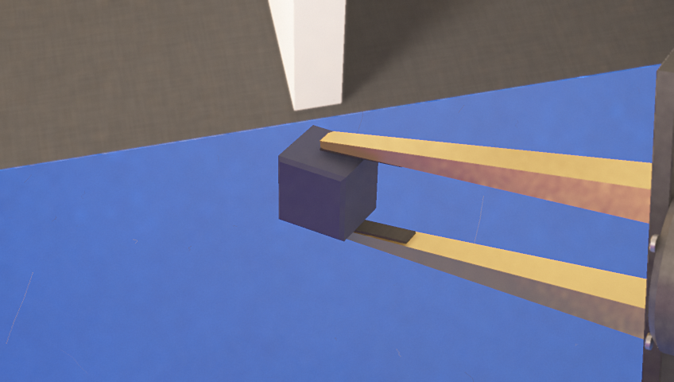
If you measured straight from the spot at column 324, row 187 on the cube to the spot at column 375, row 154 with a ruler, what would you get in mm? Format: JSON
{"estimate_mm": 20}
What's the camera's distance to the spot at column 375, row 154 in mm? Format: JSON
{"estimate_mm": 436}
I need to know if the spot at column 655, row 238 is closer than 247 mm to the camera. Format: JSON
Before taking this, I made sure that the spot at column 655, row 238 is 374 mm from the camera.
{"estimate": false}
